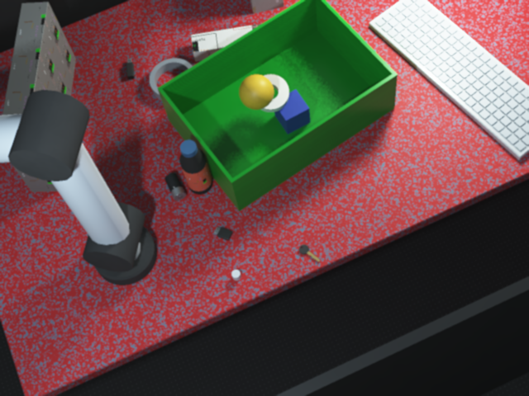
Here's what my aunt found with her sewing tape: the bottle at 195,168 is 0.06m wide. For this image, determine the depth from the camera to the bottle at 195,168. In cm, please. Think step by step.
Physical size ≈ 6.0 cm, as given
Edges: (182, 171), (207, 163)
Size in pixels = √((207 − 182)² + (171 − 163)²) = 26 px
Focal length ≈ 860 px
Depth = focal length × physical size / size in pixels = 860 × 6.0 / 26 = 198.5 cm
